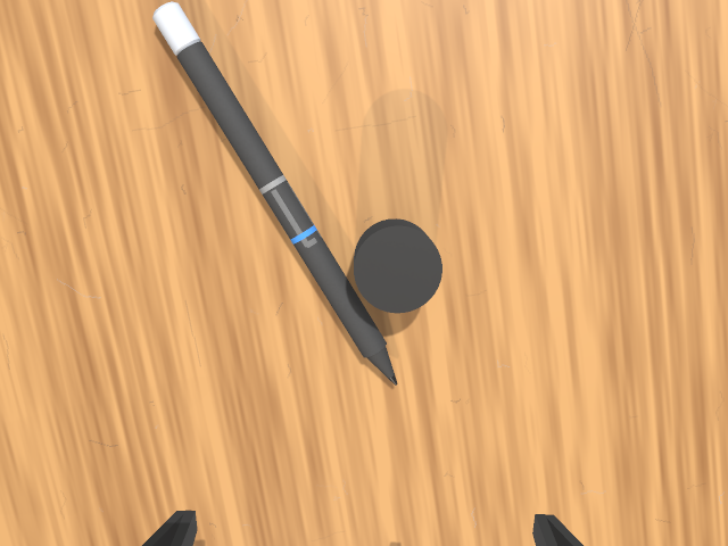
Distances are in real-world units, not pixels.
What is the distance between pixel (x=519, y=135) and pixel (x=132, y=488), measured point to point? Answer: approximately 185 mm
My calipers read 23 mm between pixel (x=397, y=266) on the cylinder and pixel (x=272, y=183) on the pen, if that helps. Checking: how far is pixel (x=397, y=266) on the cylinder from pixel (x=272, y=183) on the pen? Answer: 23 mm
